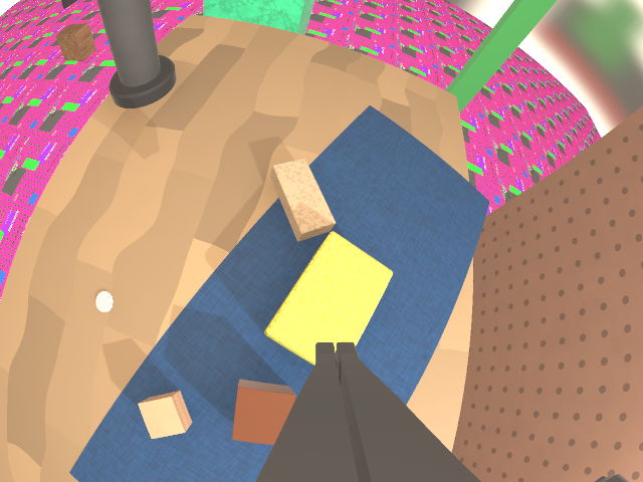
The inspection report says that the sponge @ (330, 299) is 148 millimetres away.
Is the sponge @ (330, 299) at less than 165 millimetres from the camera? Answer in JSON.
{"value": true}

